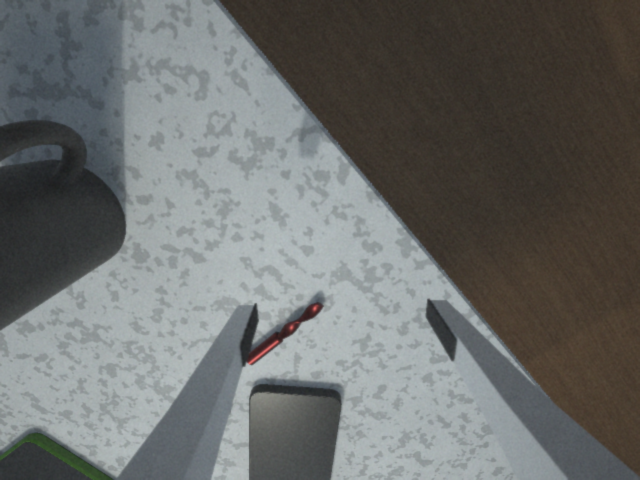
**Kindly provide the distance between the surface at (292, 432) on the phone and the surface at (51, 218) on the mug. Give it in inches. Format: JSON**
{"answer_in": 8.8}

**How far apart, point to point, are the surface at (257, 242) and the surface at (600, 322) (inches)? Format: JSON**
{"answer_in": 47.1}

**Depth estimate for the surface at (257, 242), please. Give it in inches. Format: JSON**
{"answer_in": 8}

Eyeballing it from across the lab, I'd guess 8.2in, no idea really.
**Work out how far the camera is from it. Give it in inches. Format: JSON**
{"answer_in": 8}

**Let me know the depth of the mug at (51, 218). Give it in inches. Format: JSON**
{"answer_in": 5.8}

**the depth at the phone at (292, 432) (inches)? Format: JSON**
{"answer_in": 10}

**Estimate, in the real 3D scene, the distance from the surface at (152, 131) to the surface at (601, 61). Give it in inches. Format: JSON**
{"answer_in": 37.8}

